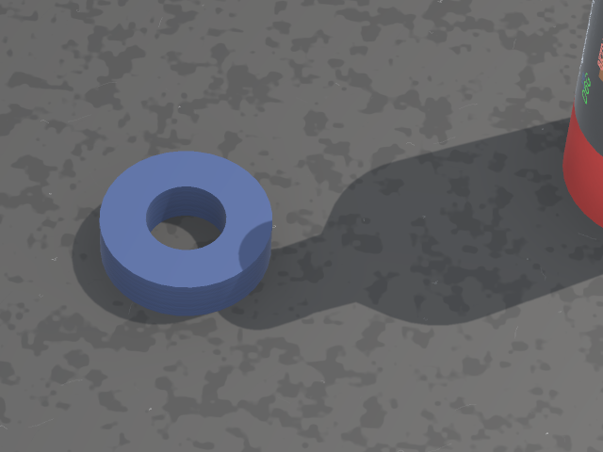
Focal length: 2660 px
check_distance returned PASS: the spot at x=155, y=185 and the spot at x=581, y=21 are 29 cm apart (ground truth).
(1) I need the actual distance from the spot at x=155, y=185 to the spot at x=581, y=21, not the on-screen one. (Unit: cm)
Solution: 29 cm
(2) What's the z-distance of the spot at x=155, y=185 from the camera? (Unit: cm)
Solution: roughly 144.1 cm
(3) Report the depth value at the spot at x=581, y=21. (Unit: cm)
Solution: roughly 156.3 cm
